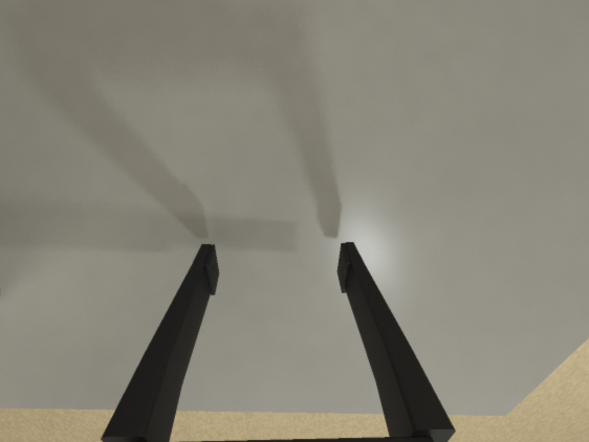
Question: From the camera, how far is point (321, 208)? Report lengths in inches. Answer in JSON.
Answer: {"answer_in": 6.9}

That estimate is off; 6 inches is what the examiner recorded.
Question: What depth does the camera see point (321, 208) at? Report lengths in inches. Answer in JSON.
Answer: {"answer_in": 6}

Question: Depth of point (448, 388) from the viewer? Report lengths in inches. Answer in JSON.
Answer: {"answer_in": 10.5}

